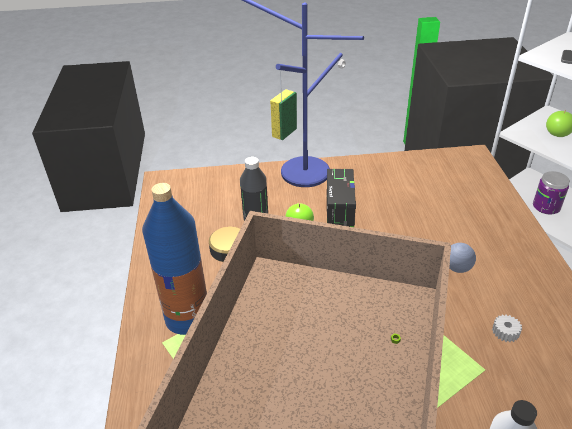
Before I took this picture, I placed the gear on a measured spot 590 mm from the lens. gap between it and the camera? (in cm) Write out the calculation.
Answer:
Distance from the camera = 59.0 cm (as stated)
So the depth is 59.0 cm.
